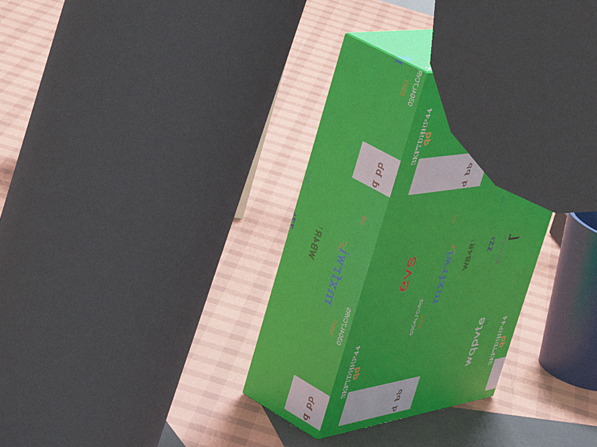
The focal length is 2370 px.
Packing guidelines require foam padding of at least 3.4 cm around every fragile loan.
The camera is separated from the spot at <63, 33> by 66.9 cm.
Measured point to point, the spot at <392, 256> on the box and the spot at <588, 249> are 21.1 cm apart.
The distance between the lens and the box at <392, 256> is 126.1 cm.
